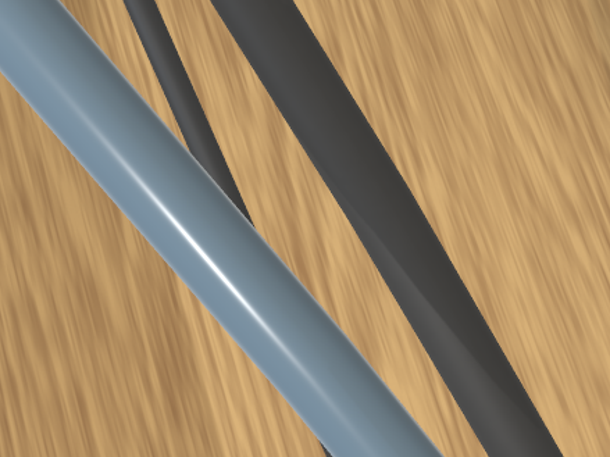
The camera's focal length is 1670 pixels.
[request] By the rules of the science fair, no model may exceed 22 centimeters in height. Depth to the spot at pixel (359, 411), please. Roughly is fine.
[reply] about 11 centimeters
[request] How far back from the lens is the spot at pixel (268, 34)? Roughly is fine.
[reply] about 13 centimeters
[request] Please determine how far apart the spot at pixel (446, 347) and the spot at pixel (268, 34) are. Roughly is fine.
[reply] about 3 centimeters
